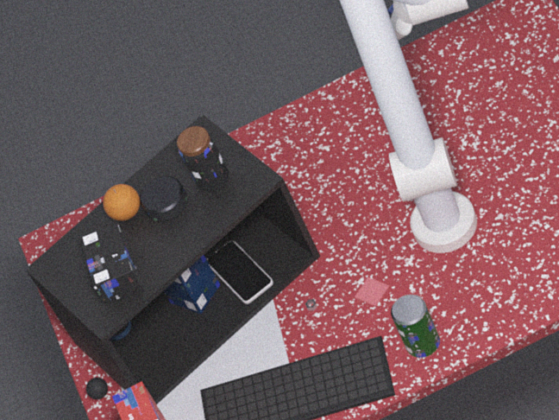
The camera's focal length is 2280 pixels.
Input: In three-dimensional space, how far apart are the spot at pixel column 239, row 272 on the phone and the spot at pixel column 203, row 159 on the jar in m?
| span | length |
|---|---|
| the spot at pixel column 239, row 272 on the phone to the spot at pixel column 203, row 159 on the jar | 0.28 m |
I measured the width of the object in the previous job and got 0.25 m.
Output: 0.28 m
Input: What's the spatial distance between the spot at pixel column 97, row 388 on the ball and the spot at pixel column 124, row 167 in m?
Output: 1.25 m
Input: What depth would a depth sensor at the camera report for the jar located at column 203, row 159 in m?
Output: 3.39 m
